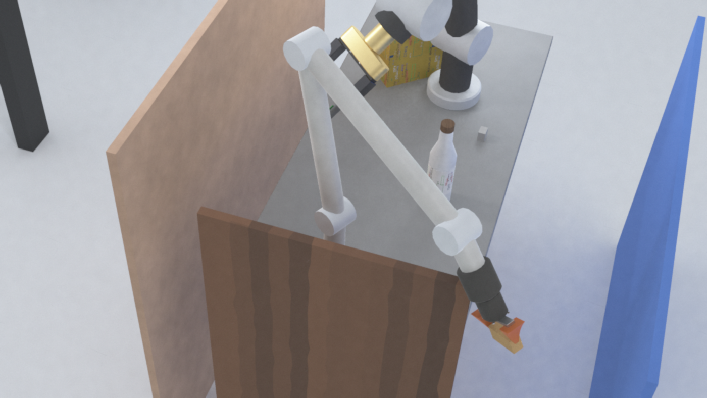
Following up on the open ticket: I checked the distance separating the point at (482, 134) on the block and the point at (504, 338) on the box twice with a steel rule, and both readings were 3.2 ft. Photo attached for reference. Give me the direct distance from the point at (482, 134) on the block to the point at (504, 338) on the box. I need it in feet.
3.2 ft.

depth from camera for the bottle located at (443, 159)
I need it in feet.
8.9 ft.

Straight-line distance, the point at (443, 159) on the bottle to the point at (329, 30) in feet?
7.9 ft.

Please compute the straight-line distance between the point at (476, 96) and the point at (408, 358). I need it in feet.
3.4 ft.

